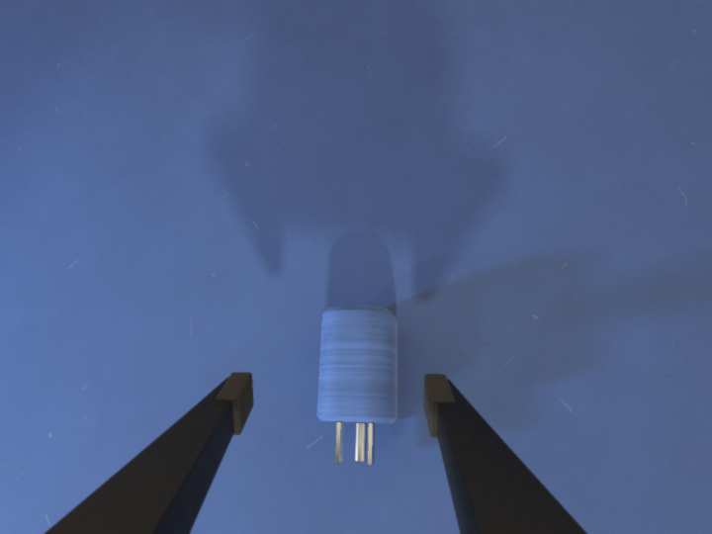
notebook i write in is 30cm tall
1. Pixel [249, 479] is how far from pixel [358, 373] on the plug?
8cm
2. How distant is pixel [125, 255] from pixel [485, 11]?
24.6cm
